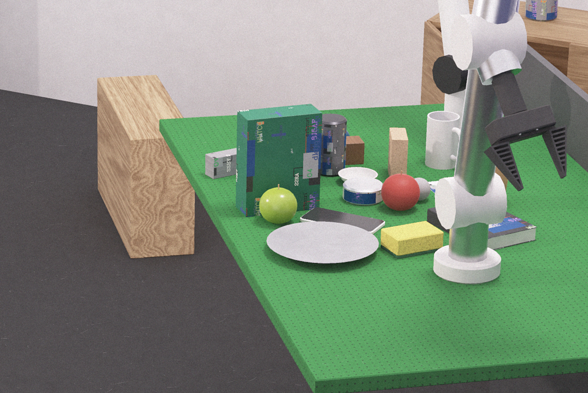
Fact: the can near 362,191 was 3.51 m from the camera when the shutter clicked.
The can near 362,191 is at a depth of 3.51 m.
